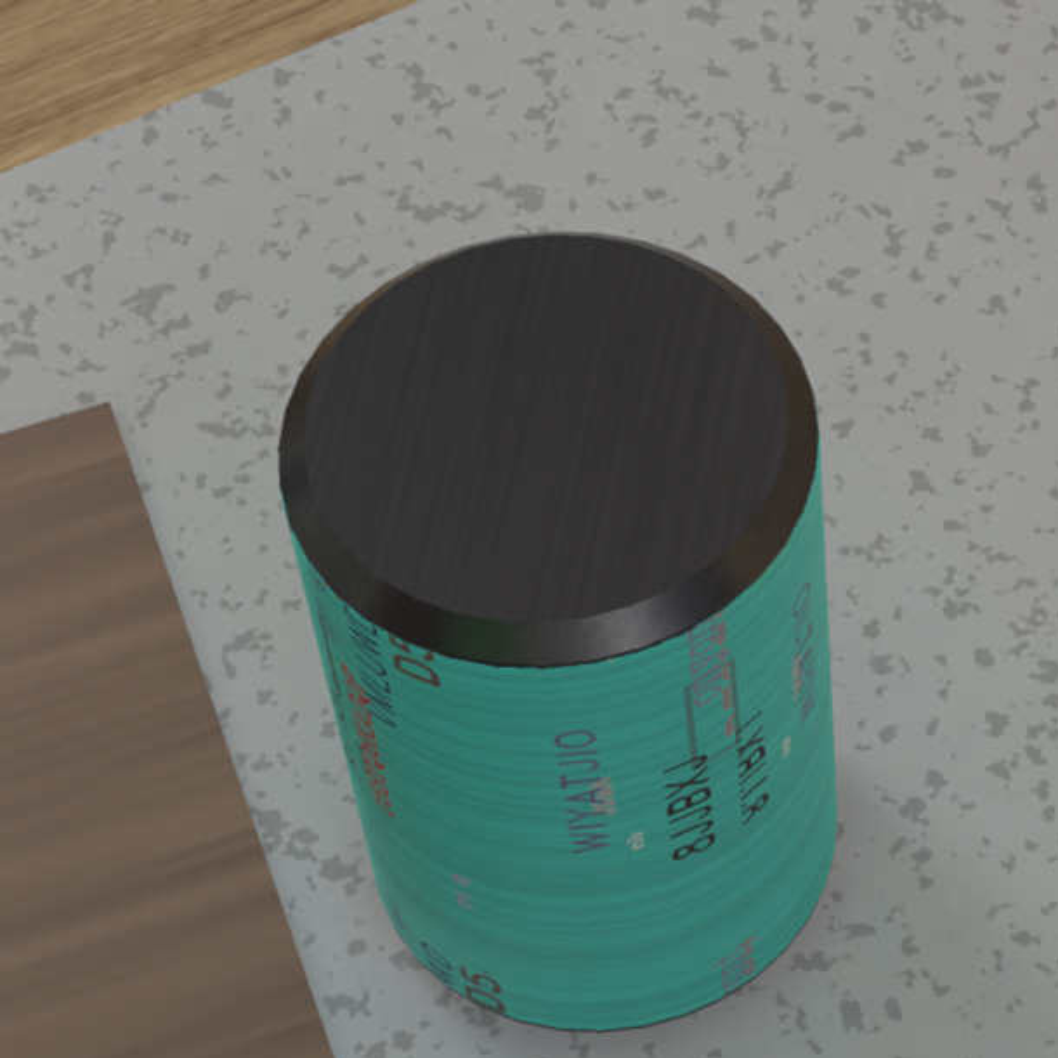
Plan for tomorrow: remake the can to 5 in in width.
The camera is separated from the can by 20 in.
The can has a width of 3 in.
